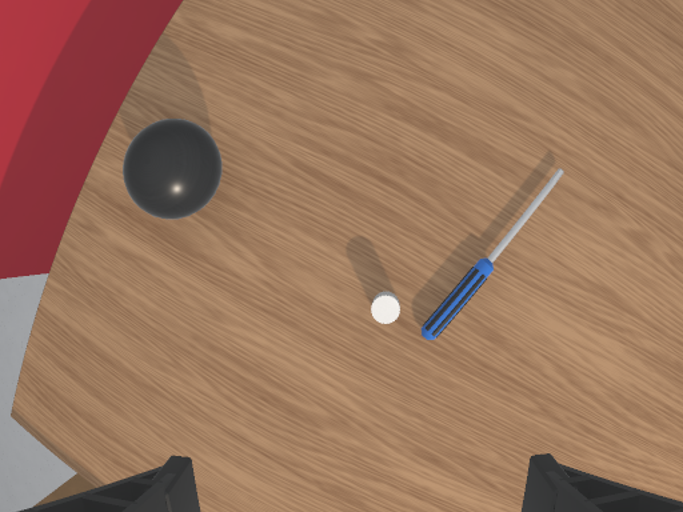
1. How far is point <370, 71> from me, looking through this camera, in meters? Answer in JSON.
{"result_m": 0.302}
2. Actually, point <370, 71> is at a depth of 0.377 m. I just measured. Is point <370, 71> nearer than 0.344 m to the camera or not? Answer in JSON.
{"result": false}
